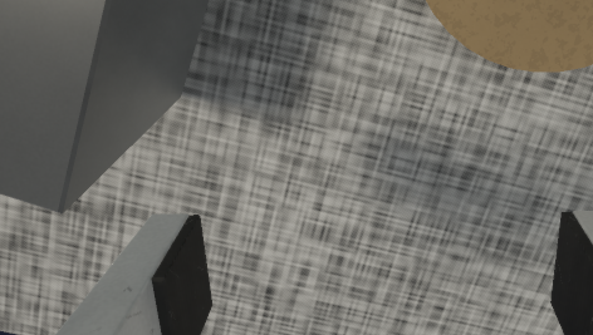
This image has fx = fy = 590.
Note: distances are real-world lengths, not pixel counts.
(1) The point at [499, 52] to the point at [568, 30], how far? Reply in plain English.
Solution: Just about 24 mm.
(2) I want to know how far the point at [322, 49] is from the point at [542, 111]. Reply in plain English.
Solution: Close to 81 mm.
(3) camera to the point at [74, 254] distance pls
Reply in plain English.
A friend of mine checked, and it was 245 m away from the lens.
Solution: I think there's been a mix-up: it looks like 245 mm, not 245 m.
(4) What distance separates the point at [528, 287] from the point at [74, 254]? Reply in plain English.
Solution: Looks like 180 mm.
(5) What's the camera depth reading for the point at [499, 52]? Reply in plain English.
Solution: Roughly 188 mm from the viewpoint.
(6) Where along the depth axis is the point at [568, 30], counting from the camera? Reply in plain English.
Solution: That's 182 mm.
